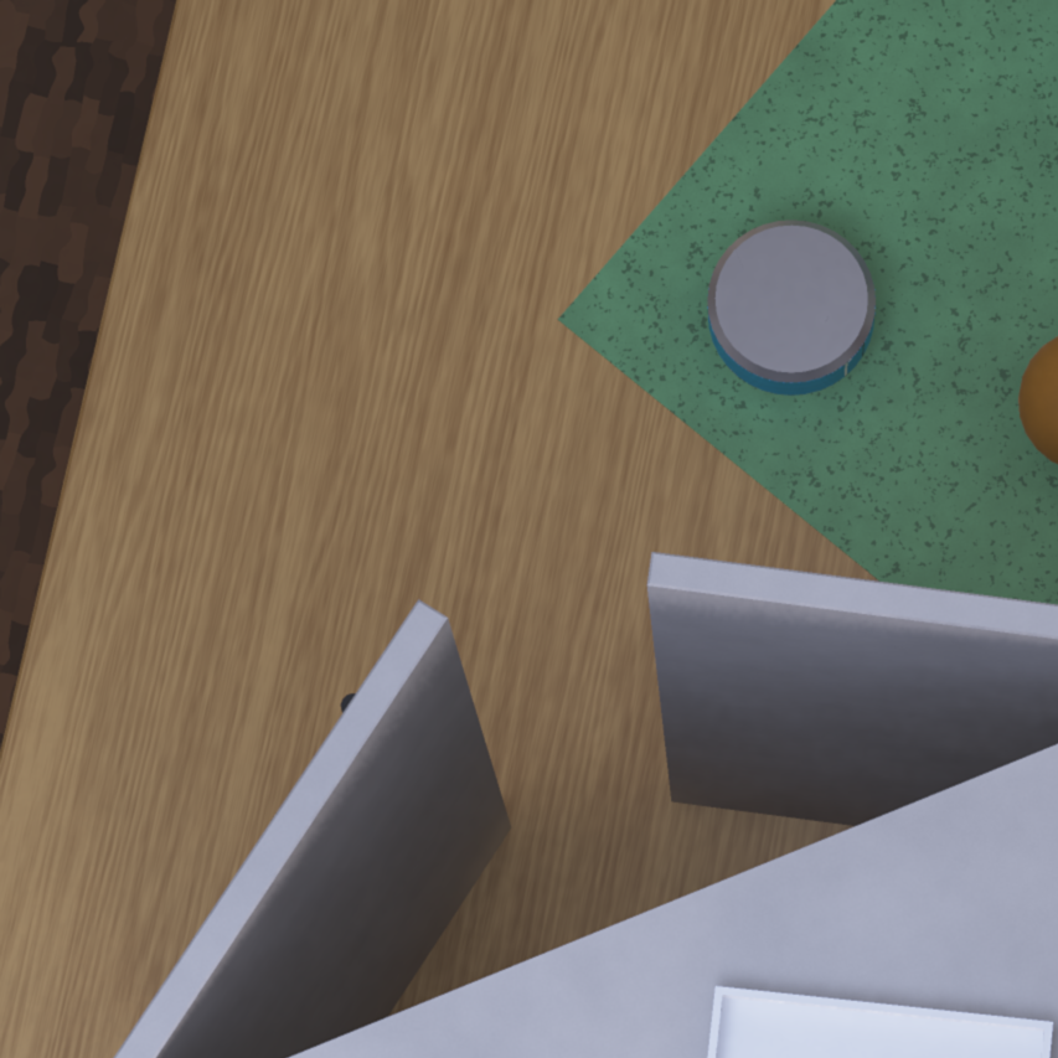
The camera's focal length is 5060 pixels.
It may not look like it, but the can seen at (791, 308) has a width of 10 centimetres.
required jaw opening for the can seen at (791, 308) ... 10 centimetres
